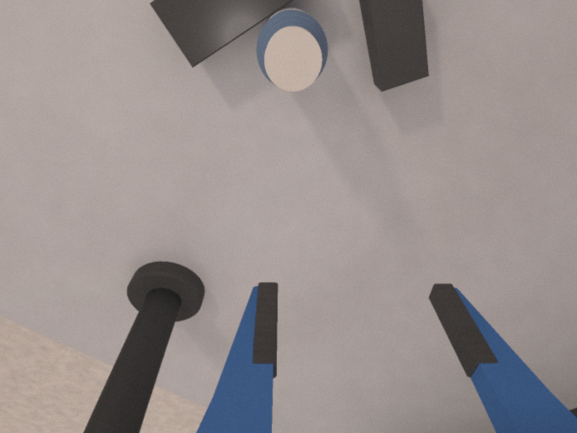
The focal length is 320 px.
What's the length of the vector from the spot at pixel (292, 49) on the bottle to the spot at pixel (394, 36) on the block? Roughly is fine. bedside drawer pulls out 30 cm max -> 11 cm
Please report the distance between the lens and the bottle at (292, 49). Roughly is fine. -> 16 cm
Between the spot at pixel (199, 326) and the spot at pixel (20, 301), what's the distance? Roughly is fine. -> 23 cm
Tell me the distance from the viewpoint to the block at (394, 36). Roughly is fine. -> 23 cm
